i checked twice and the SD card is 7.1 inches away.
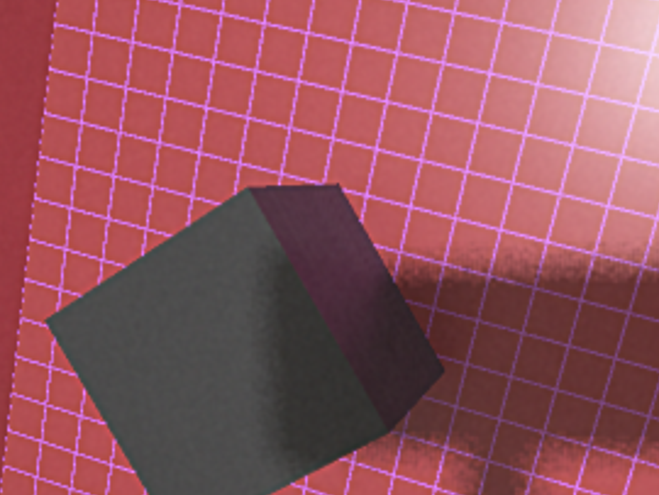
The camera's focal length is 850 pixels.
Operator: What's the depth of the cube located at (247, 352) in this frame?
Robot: 5.9 inches
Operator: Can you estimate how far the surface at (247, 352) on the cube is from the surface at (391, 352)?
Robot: 1.2 inches
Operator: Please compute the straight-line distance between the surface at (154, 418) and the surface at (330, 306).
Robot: 1.5 inches
